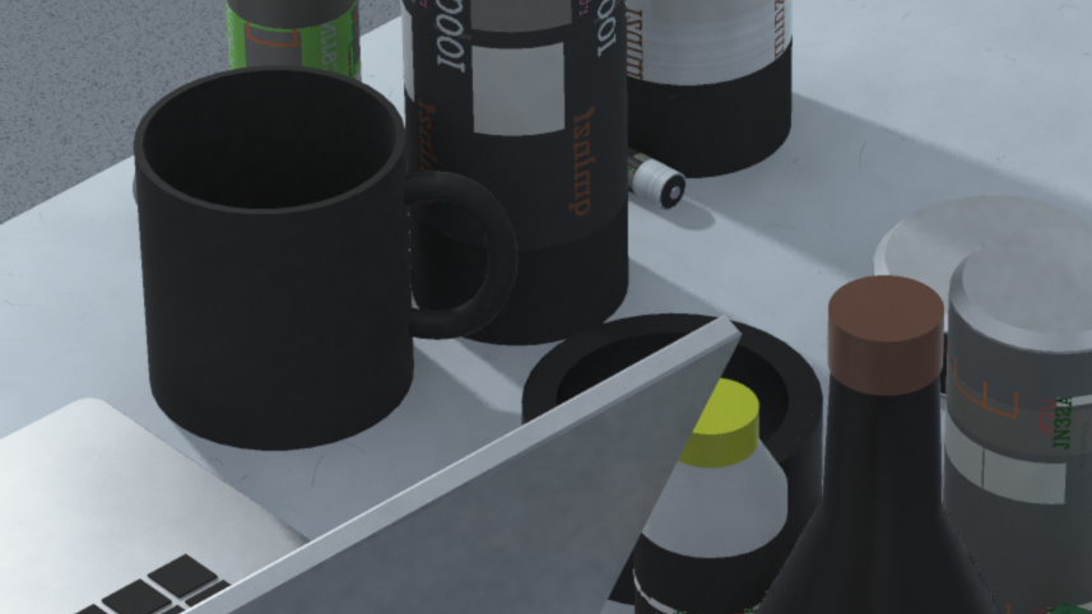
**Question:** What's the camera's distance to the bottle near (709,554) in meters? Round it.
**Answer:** 1.8

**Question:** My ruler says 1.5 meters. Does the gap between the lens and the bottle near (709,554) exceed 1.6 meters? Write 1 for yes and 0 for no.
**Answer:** 0

